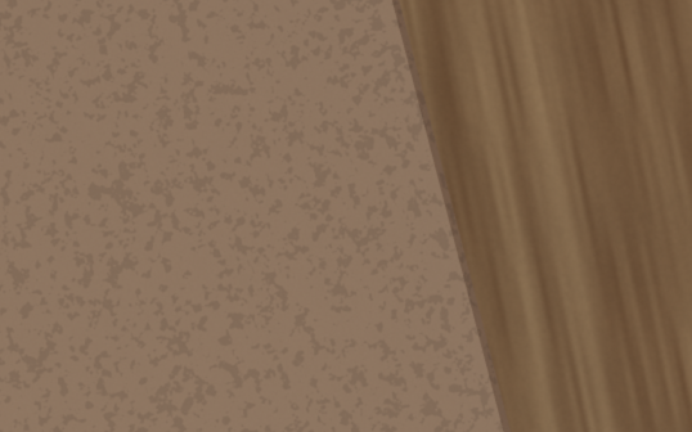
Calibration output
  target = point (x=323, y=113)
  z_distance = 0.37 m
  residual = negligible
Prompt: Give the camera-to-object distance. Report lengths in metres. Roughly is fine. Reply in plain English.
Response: The answer is 0.37 m.

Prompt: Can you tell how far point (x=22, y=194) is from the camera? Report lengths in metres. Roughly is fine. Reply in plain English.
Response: The depth is 0.37 m.

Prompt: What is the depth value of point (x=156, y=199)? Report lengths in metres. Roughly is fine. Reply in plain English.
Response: It's 0.37 m away.

